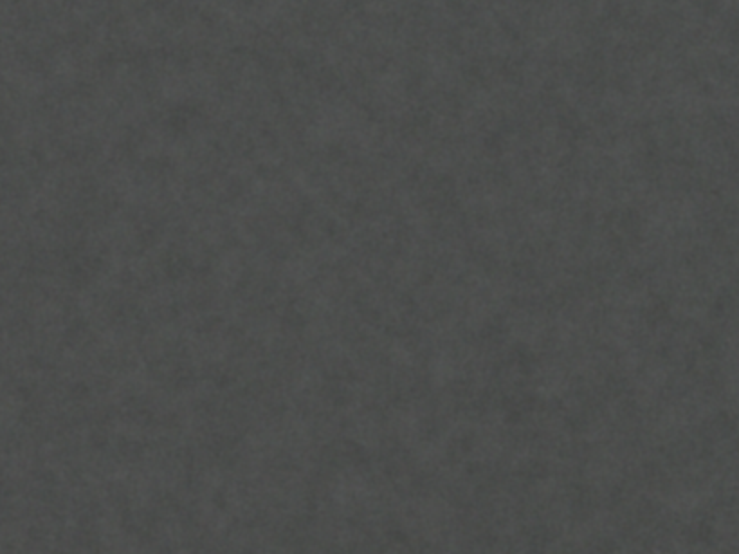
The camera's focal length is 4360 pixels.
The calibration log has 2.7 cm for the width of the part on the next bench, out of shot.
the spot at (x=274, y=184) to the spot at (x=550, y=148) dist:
1.8 cm
